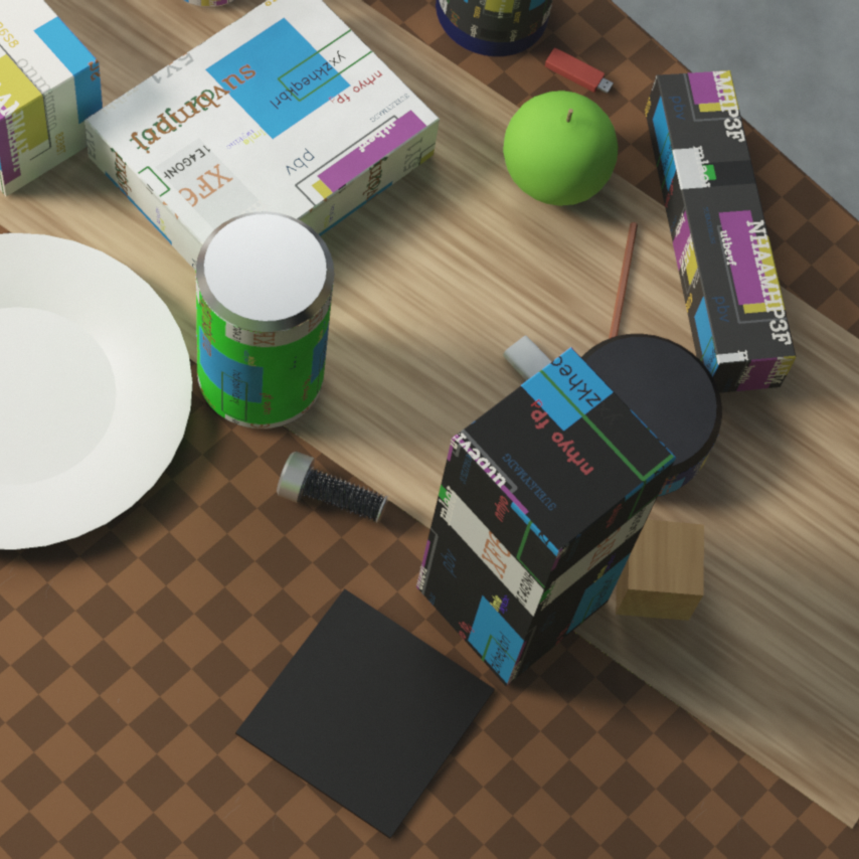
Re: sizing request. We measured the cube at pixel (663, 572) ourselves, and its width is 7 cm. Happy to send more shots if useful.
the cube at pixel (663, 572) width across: 7 cm
